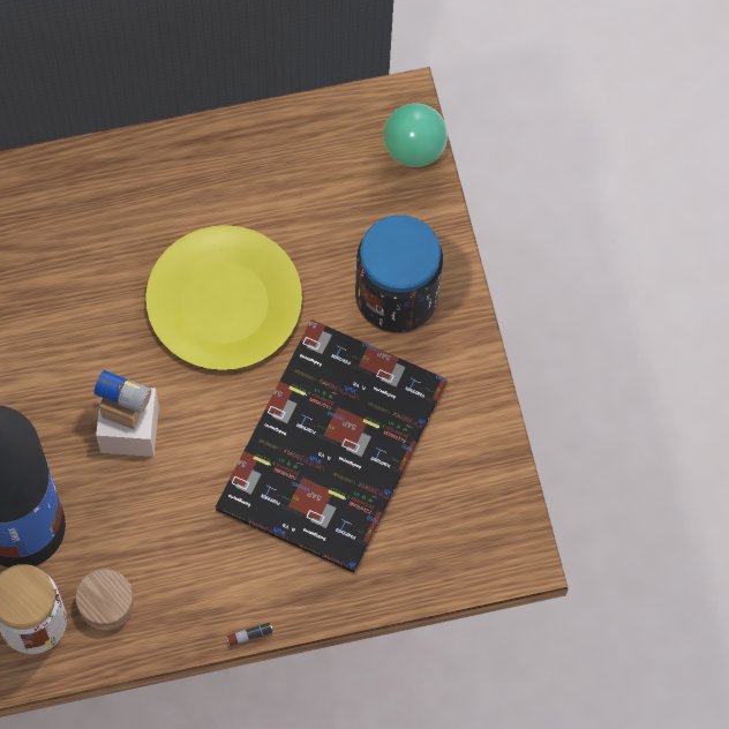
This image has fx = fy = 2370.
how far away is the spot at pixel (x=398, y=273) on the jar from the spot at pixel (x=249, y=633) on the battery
38 centimeters
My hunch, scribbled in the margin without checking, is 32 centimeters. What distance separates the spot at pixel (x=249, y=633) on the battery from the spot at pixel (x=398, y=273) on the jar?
Around 38 centimeters, point to point.
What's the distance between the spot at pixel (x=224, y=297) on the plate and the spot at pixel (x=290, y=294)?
About 7 centimeters.
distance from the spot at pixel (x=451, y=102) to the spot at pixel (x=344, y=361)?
~112 centimeters
